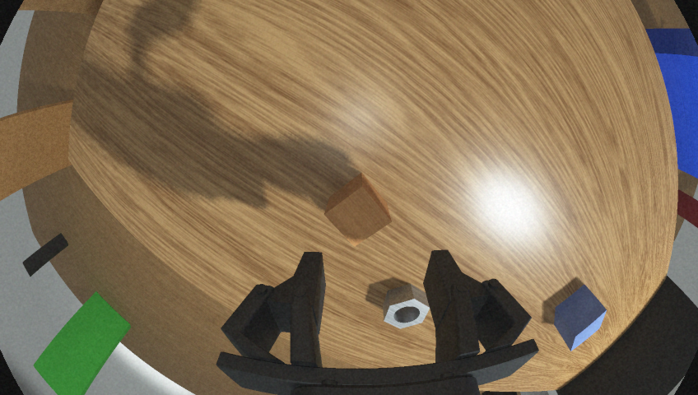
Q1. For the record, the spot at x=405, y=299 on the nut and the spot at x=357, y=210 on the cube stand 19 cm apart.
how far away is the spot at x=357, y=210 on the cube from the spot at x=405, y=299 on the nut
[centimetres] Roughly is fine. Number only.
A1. 19

